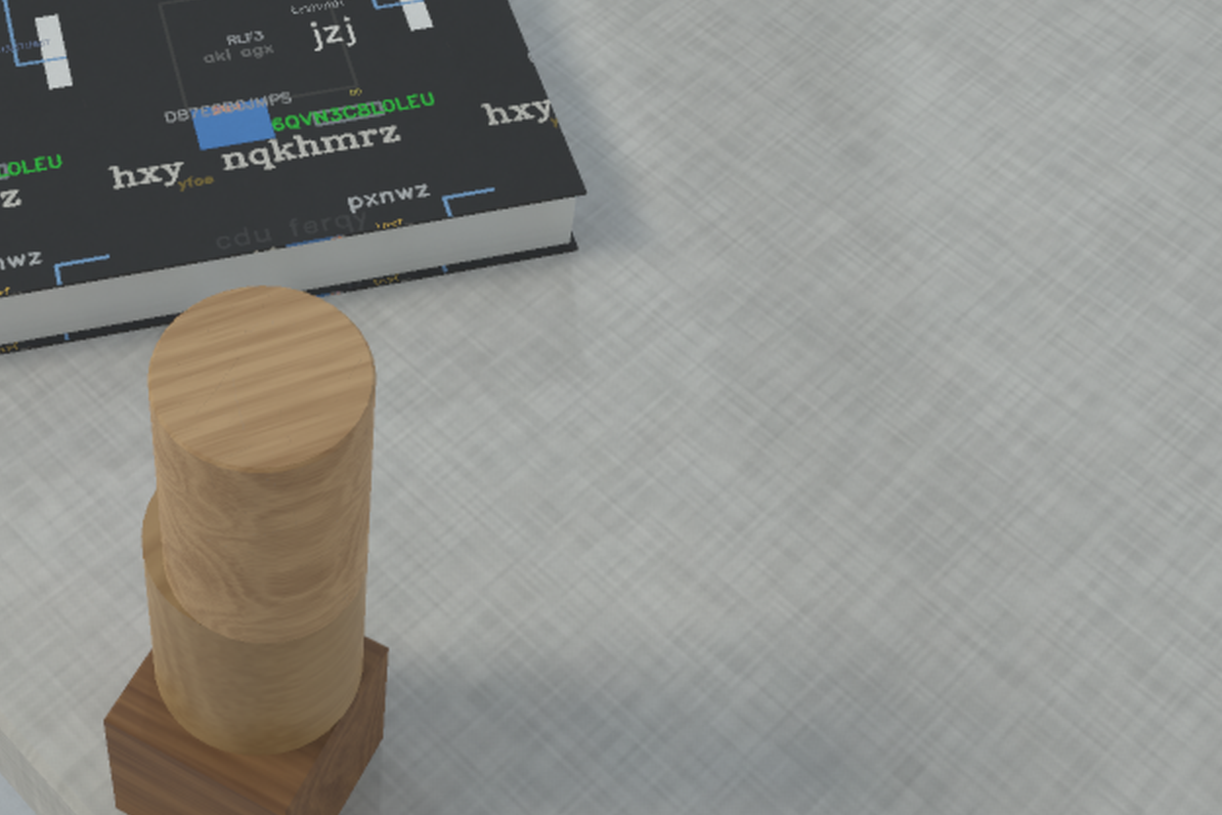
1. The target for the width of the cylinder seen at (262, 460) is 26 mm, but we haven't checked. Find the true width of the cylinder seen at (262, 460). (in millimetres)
32
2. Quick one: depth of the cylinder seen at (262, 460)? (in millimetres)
306
